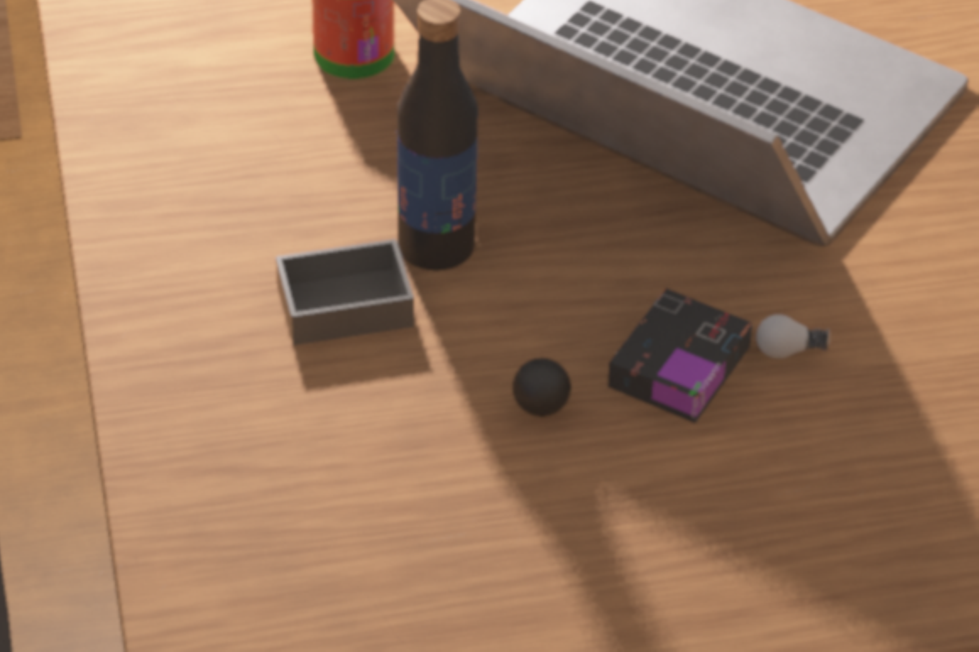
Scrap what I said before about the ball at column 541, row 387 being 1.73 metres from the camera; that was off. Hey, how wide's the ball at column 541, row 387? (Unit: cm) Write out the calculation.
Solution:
Distance ≈ 209.9 cm
Edge pixels: (513, 387), (570, 387)
Size in pixels = 570 - 513 = 57 px
Focal length ≈ 2920 px
Real size = distance * size in pixels / focal length = 209.9 * 57 / 2920 = 4.1 cm
